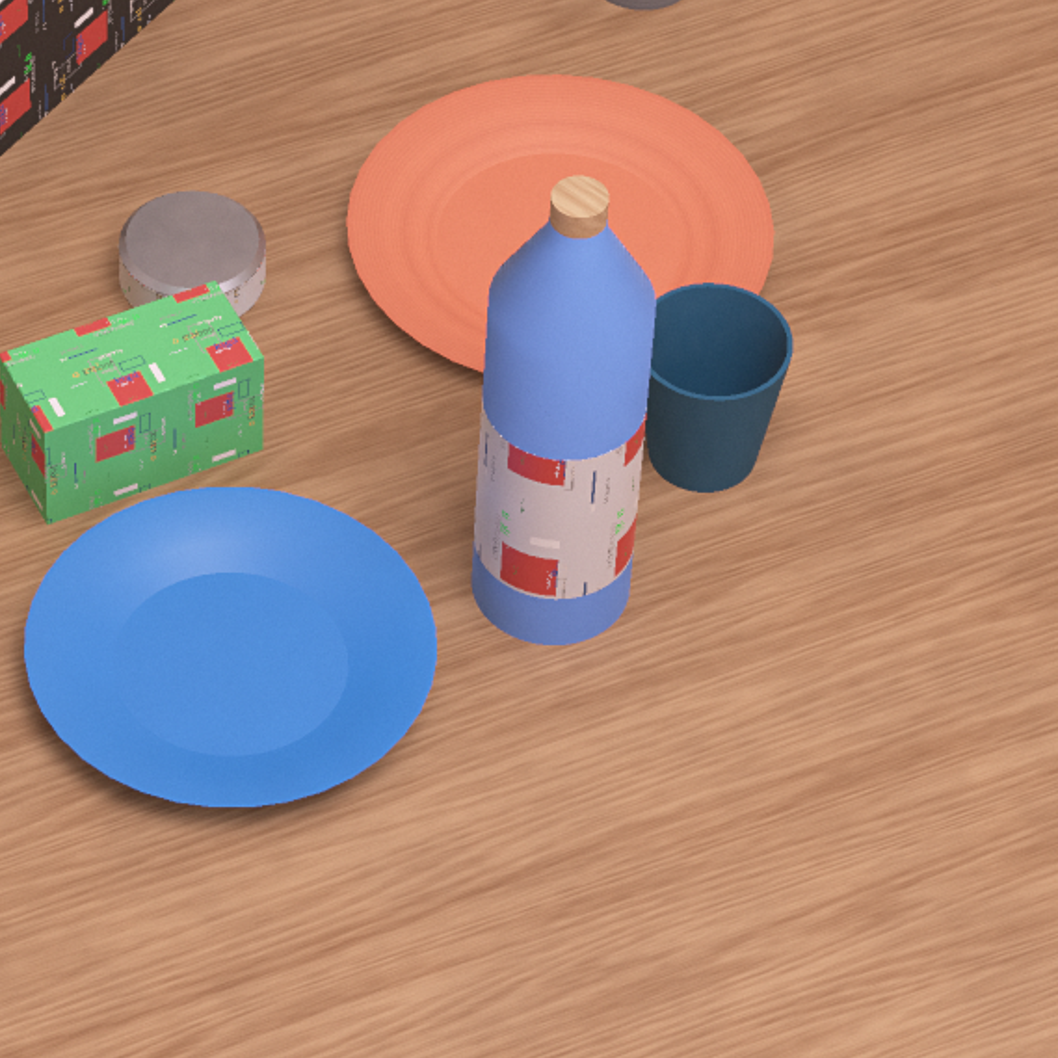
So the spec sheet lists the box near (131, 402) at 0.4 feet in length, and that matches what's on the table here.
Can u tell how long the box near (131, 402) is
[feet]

The stated value is 0.4 feet.

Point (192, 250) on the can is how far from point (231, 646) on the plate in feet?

0.7 feet

